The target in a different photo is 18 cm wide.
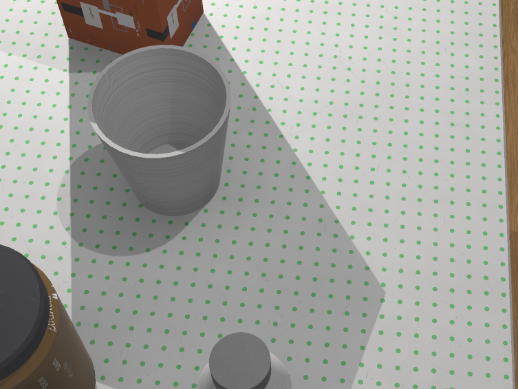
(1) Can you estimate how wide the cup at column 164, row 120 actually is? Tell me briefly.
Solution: Probably around 8.8 cm.
